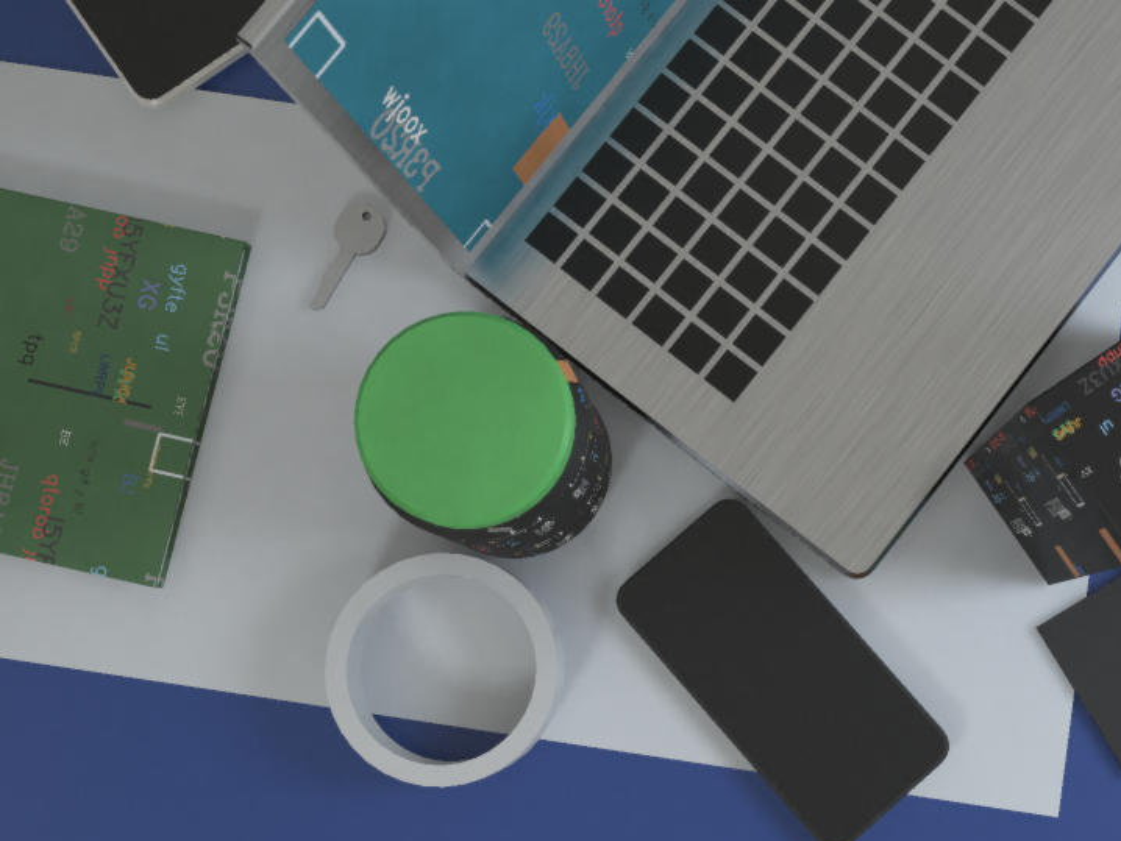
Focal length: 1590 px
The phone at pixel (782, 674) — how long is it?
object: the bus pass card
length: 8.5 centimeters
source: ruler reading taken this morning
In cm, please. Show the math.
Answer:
Depth: about 64.9 cm
Edge pixels: (668, 543), (895, 803)
Apparent size = sqrt((895 - 668)^2 + (803 - 543)^2) = 345 px
Real size = depth * apparent size / focal length = 64.9 * 345 / 1590 = 14.1 cm
